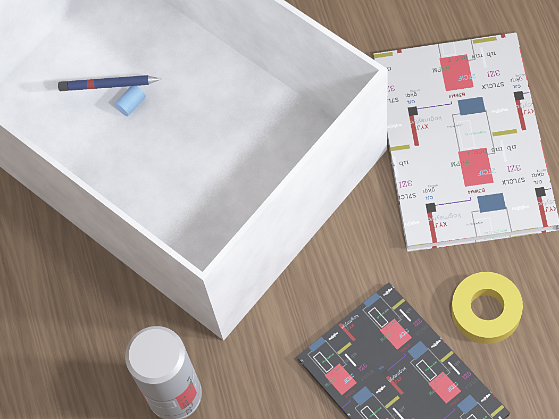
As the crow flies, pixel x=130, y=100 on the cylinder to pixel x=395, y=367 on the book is 0.39 metres.
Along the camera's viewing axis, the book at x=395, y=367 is 1.32 metres out.
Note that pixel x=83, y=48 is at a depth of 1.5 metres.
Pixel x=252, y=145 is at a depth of 1.44 metres.
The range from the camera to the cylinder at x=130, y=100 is 1.45 metres.
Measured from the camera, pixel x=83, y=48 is 1.5 metres away.
